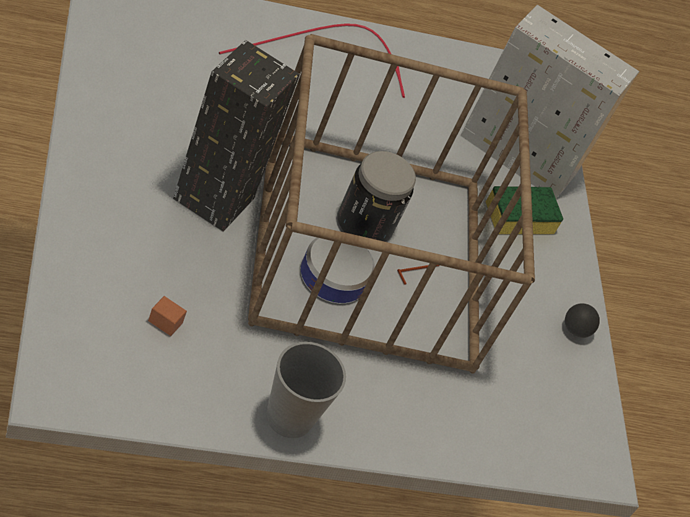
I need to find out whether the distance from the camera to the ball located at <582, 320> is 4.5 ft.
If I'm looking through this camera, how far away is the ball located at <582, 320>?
About 5.8 ft.
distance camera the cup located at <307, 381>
About 5.2 ft.
